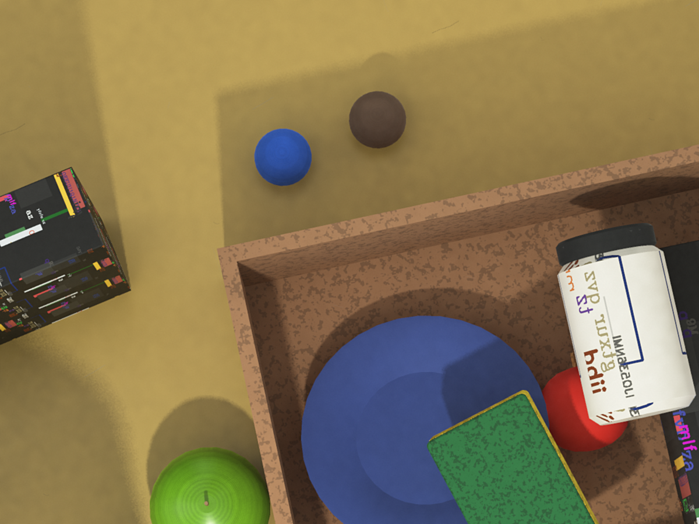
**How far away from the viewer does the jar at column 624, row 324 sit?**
around 1.73 metres

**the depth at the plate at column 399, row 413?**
around 1.83 metres

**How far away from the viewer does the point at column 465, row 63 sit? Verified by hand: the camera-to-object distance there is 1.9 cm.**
It looks closer to 1.9 metres, so I'd double-check that 1.9 cm.

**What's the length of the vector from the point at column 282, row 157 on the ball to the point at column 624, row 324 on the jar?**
around 0.27 metres

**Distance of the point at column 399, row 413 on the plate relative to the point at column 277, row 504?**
around 0.14 metres

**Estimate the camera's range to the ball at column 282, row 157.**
around 1.85 metres

